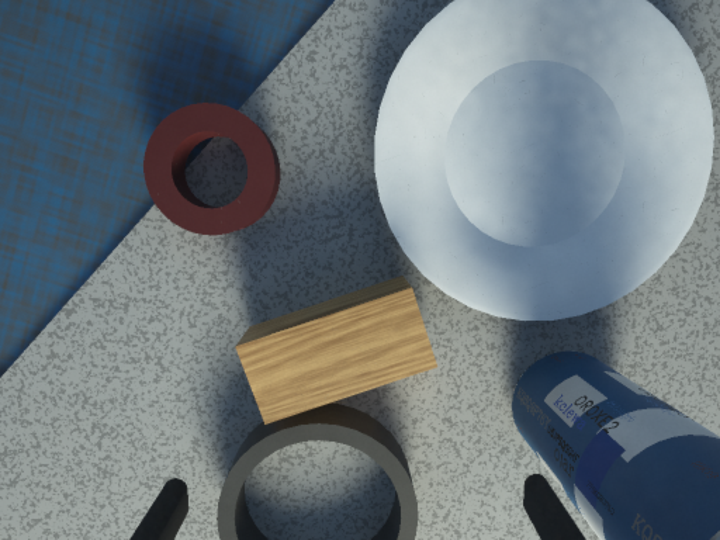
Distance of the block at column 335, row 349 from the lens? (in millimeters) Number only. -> 213
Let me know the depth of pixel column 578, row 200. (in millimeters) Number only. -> 237
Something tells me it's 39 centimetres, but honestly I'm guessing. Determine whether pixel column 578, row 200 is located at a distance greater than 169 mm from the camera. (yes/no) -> yes
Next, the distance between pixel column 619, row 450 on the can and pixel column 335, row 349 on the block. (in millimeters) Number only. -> 109
